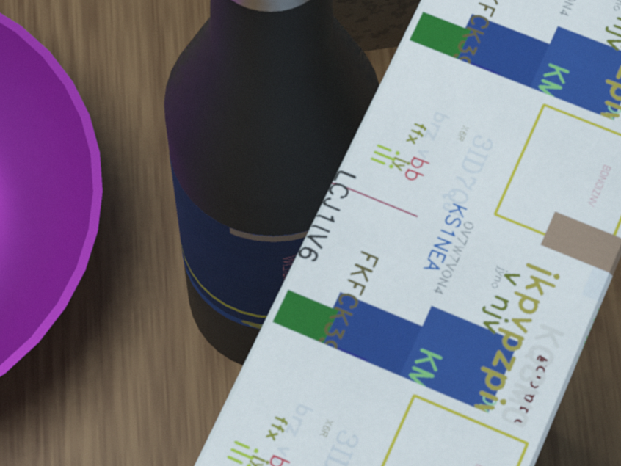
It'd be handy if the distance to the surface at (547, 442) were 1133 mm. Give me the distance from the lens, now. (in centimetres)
63.2
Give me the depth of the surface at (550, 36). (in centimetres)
37.4
